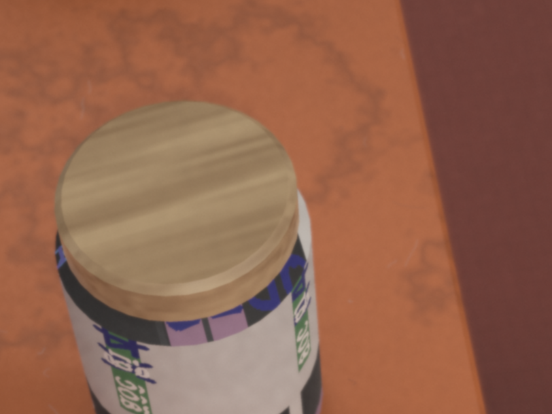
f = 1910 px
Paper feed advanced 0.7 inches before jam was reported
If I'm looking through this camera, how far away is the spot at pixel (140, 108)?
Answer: 18.8 inches from the camera.
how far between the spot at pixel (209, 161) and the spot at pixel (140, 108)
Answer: Around 1 inch.
